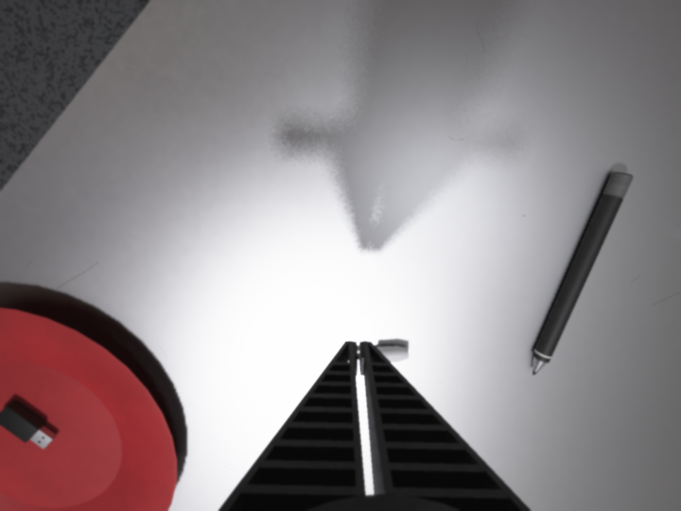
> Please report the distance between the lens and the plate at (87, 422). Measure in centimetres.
26.3
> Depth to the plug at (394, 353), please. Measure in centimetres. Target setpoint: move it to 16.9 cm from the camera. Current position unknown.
23.9
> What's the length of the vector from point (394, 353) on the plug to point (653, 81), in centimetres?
22.2
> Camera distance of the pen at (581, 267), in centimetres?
22.2
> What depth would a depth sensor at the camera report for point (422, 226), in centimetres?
22.7
